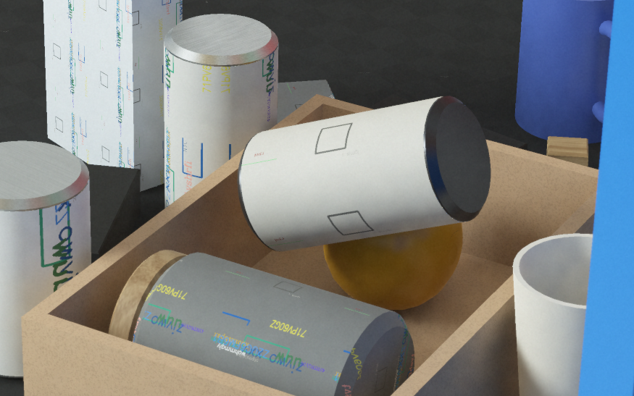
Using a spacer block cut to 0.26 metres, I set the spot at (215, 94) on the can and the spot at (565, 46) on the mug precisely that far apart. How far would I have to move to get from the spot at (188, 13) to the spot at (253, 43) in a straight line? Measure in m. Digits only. 0.34
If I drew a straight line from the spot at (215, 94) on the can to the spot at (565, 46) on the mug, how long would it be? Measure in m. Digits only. 0.26
